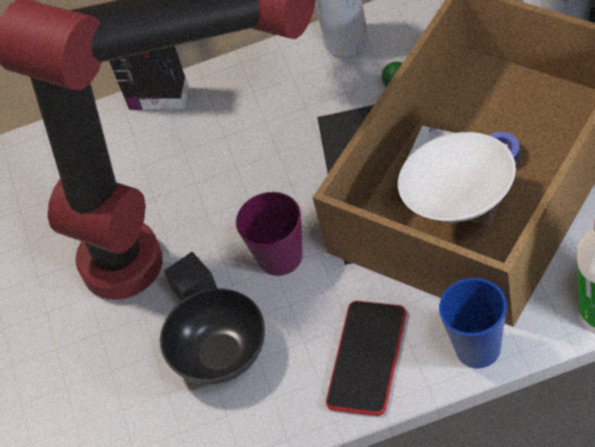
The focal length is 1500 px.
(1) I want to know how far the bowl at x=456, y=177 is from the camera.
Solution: 183 cm from the camera.
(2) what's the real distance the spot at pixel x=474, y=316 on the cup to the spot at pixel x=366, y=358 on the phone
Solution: roughly 14 cm
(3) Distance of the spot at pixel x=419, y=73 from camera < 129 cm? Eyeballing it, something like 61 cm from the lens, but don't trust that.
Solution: no
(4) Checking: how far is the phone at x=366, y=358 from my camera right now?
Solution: I'd say 179 cm.
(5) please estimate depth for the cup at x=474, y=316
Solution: It's about 177 cm away.
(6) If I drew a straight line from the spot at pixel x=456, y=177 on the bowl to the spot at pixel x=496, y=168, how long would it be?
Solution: Estimated: 5 cm.
